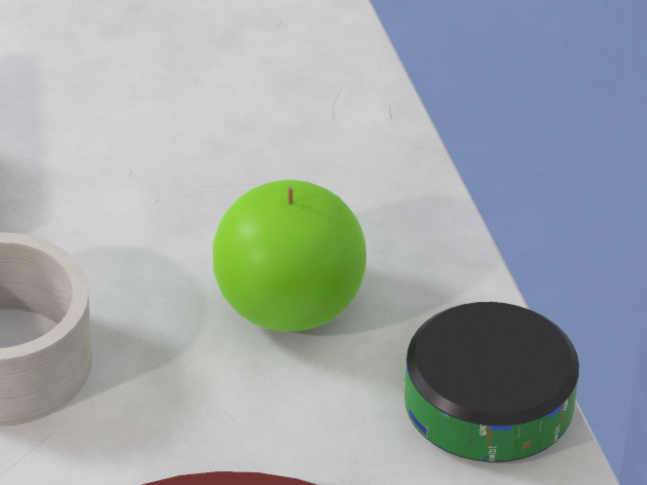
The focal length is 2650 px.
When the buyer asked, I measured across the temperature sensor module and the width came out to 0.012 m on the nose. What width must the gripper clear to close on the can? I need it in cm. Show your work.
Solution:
Distance: about 130.0 cm
Opposite edges: (406, 373), (576, 390)
Apparent size = sqrt((576 - 406)^2 + (390 - 373)^2) = 171 px
True size = distance * apparent size / focal length = 130.0 * 171 / 2650 = 8.4 cm
